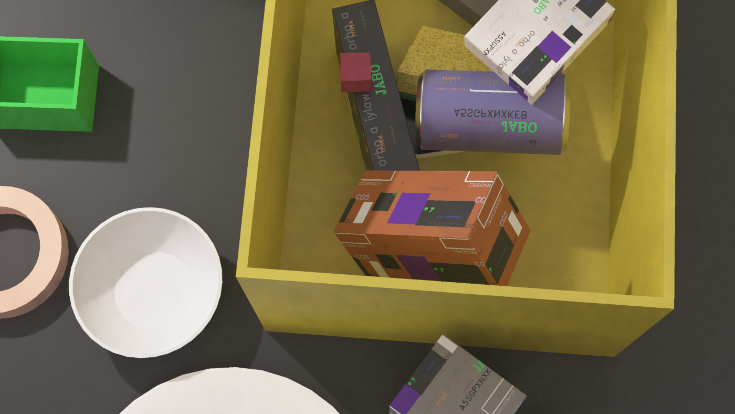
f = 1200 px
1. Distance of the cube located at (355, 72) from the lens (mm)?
I'd estimate 971 mm.
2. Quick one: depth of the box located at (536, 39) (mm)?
The depth is 928 mm.
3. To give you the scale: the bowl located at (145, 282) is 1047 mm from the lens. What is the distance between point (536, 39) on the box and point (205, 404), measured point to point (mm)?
Straight line: 406 mm.
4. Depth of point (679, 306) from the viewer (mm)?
The camera is 1040 mm from point (679, 306).
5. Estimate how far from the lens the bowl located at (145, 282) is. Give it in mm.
No need to estimate: it's 1047 mm.
